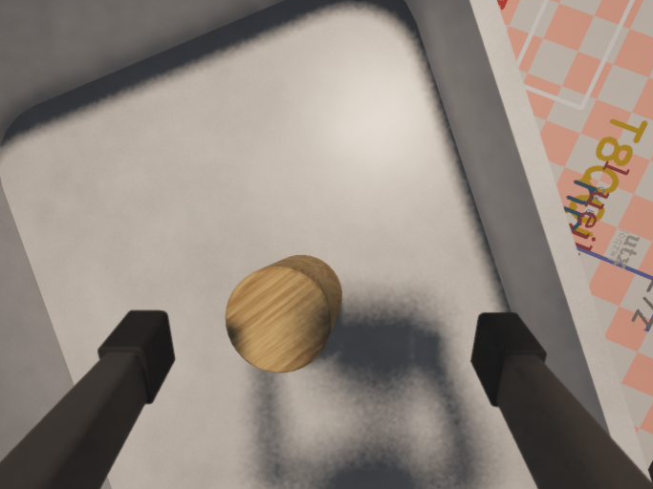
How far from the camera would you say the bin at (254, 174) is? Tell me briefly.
It's roughly 8.6 in from the lens.
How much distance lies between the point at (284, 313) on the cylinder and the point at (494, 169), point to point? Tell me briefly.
3.8 in or so.
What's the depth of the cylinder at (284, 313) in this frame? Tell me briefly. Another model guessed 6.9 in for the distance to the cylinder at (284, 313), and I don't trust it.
6.4 in from the camera.
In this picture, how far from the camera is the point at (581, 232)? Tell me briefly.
Maybe 8 in.
